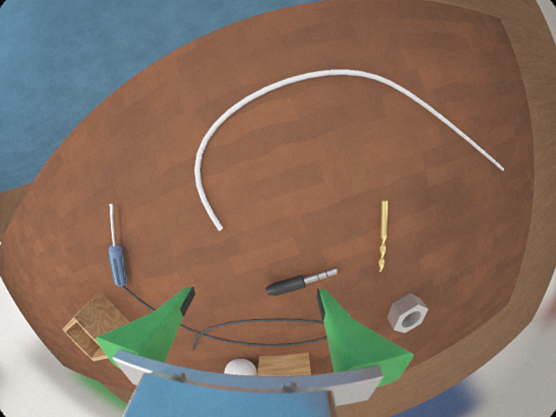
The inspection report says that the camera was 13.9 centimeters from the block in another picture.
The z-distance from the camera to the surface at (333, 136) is 14.6 centimeters.
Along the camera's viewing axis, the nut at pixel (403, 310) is 17.5 centimeters out.
